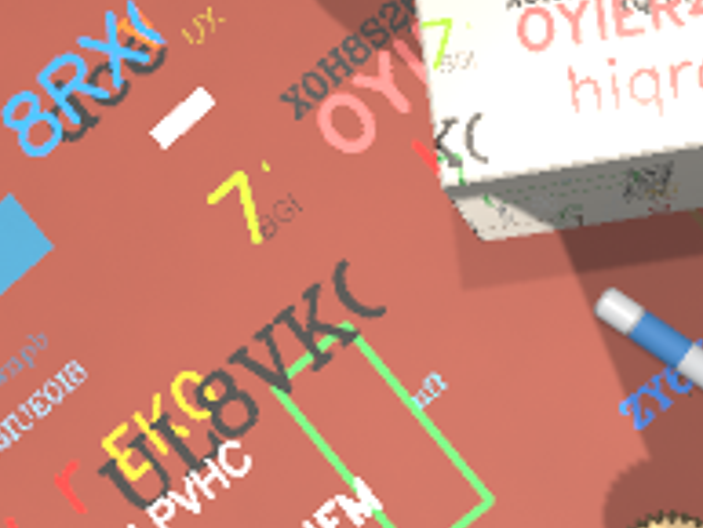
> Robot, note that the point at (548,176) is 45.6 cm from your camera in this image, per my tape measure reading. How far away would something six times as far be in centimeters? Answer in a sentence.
It works out to 273.6 cm.
